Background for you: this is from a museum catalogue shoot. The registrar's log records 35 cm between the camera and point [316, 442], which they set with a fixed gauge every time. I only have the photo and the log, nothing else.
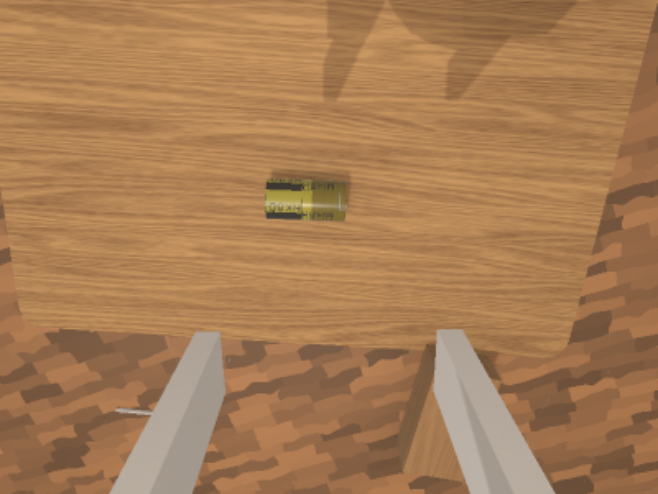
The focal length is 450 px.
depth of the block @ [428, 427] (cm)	31
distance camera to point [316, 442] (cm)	35
